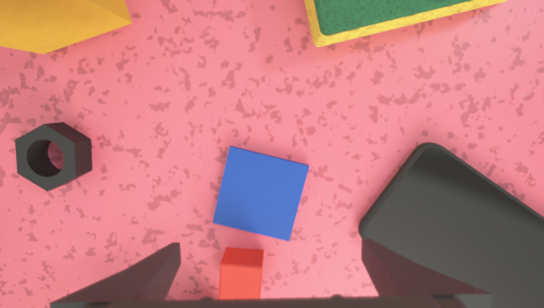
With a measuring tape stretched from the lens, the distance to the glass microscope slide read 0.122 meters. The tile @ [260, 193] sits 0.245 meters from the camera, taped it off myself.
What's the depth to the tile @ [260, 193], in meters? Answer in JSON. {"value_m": 0.245}
